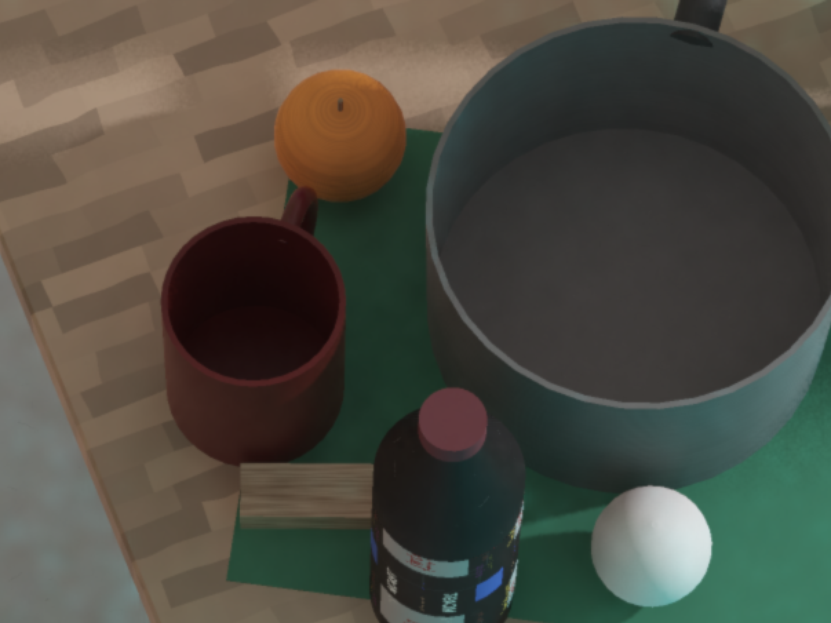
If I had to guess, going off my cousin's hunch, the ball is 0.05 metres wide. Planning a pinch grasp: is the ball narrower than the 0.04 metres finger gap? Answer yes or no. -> no
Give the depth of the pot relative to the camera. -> 2.59 metres
